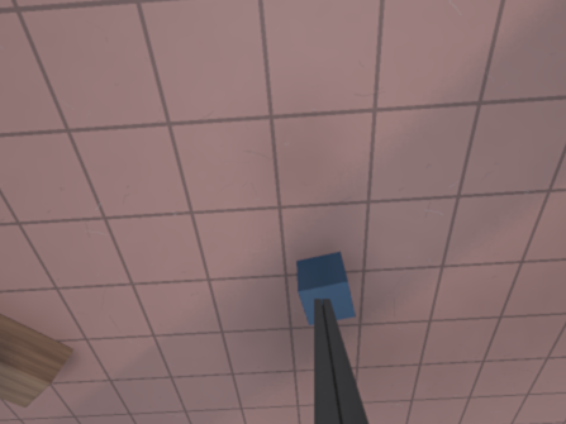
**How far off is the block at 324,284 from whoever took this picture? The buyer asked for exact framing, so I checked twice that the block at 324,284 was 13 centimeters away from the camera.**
13 centimeters

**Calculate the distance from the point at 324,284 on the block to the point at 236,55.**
9 centimeters

